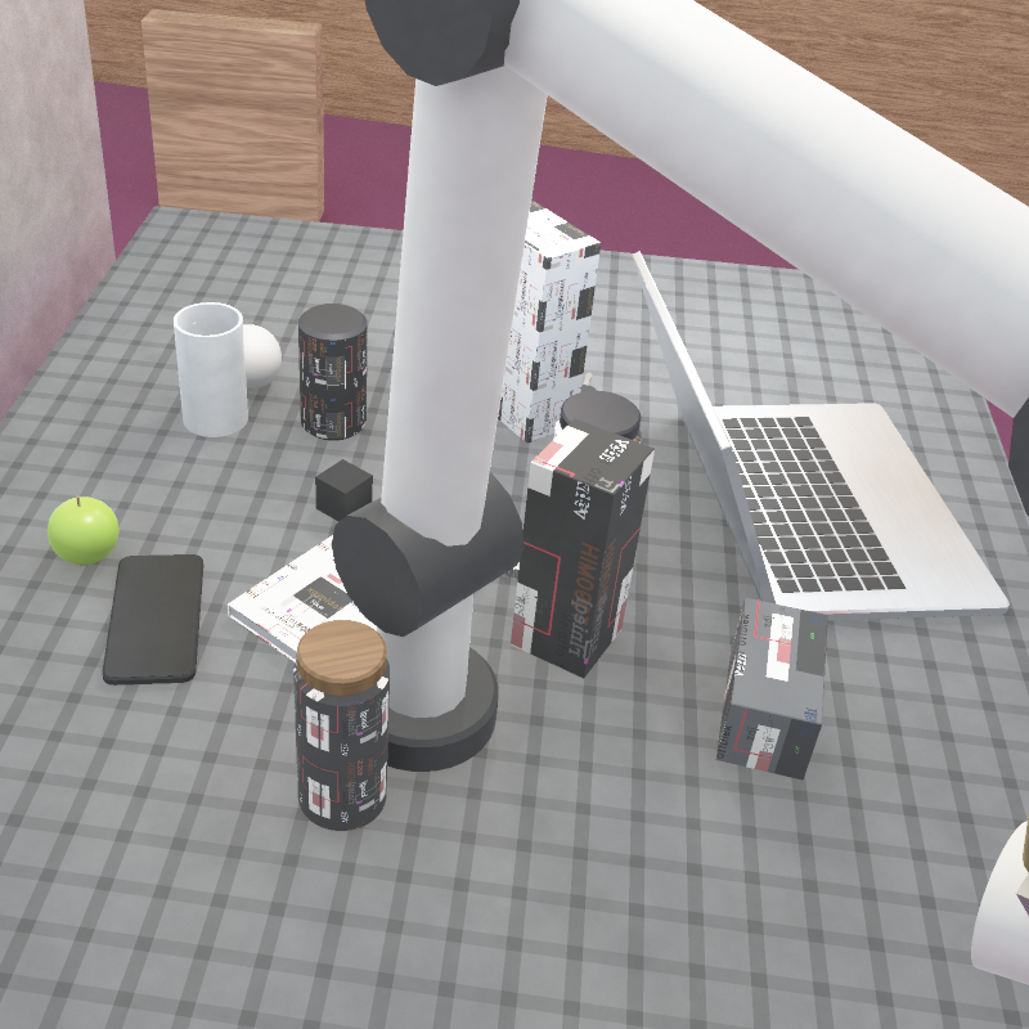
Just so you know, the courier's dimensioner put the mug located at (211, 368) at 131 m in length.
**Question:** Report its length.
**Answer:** It looks closer to 131 mm, so I'd double-check that 131 m.

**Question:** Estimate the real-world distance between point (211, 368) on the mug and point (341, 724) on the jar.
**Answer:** About 503 mm

